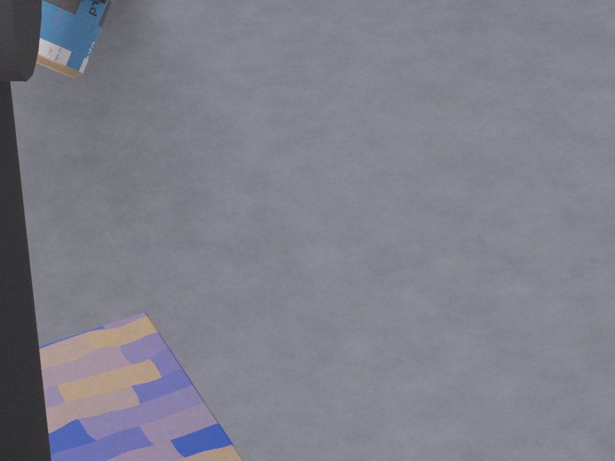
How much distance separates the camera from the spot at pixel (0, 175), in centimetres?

107.6cm

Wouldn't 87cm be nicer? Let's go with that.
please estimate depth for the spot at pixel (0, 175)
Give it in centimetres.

107.6cm

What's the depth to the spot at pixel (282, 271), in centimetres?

297.9cm

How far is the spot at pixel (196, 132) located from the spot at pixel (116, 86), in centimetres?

17.8cm

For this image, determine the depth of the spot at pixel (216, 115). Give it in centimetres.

326.6cm

